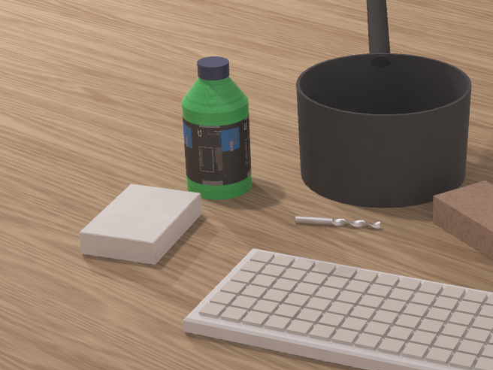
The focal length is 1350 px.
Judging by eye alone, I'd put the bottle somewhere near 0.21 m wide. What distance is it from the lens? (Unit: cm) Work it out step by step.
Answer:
True size ≈ 6.2 cm
Endpoints: (183, 129), (249, 126)
Apparent size = √((249 − 183)² + (129 − 126)²) = 66 px
Distance from the camera = focal length × true size / apparent size = 1350 × 6.2 / 66 = 126.8 cm
